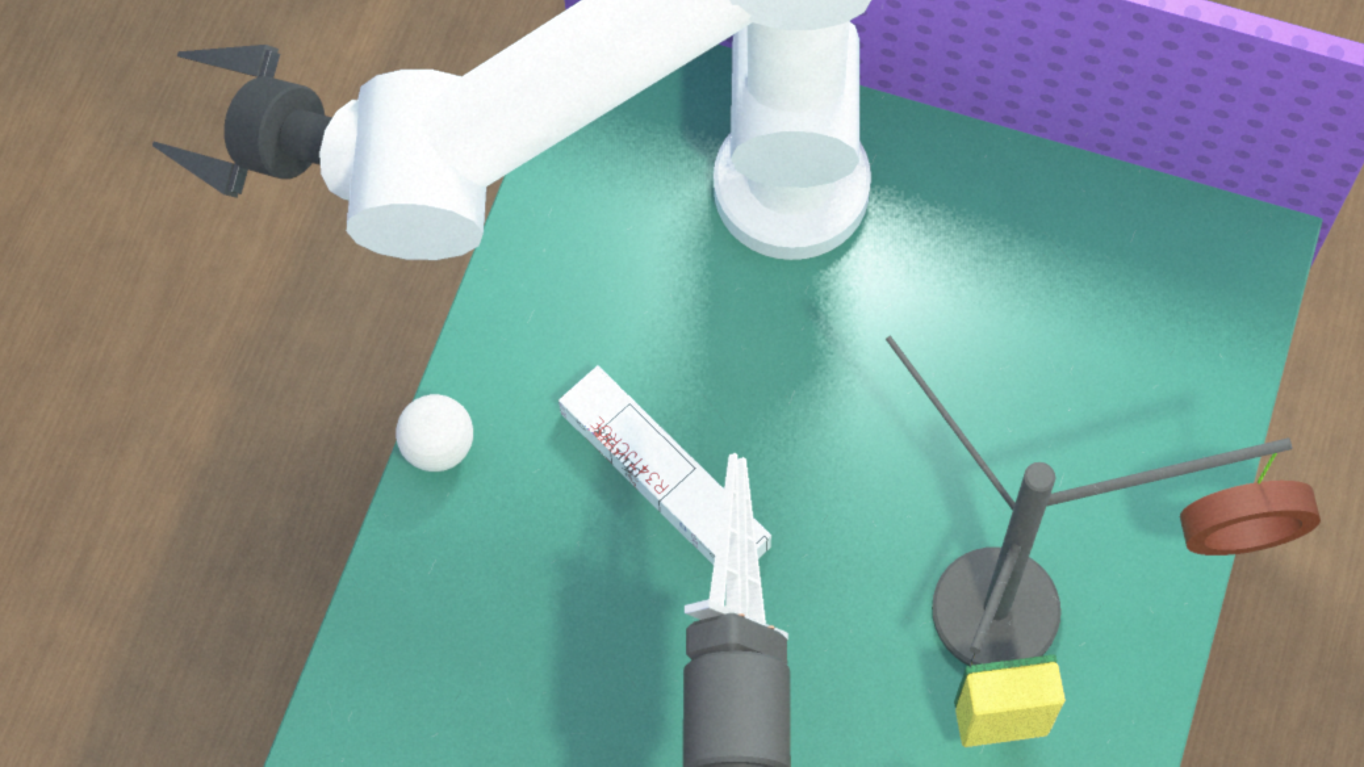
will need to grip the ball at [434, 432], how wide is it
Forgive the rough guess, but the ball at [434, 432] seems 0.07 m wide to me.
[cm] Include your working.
Depth ≈ 219.1 cm
Opposite edges: (396, 433), (472, 433)
Span in the image = 472 - 396 = 76 px
Focal length ≈ 2550 px
True span = depth · span in the image / focal length = 219.1 · 76 / 2550 = 6.5 cm
